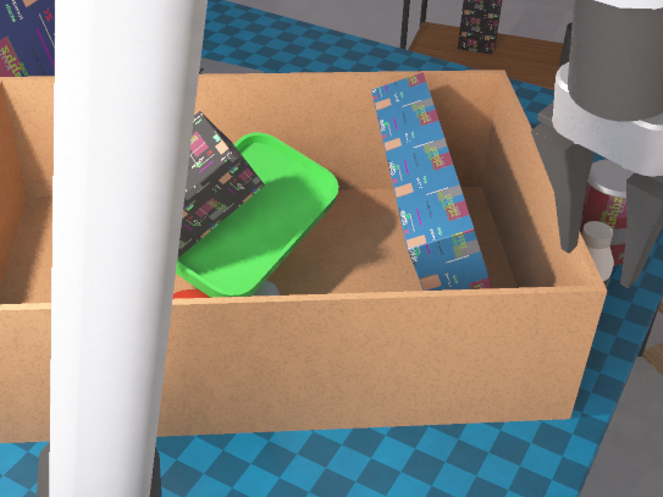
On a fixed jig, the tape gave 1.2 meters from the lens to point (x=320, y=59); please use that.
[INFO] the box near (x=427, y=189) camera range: 0.734 meters
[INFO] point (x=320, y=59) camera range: 1.2 meters
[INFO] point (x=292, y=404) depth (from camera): 0.705 meters
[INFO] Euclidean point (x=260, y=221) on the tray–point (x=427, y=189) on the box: 0.161 meters
